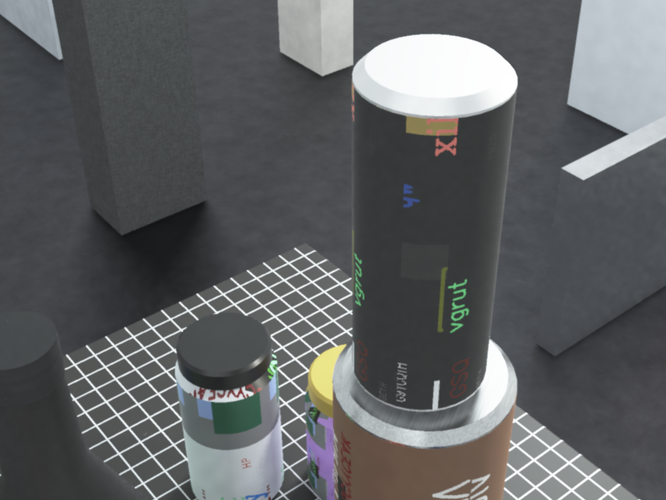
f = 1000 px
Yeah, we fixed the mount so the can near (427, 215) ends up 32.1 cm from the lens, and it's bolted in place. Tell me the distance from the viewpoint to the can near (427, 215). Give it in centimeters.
32.1
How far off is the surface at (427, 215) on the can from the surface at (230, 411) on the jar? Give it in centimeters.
30.6
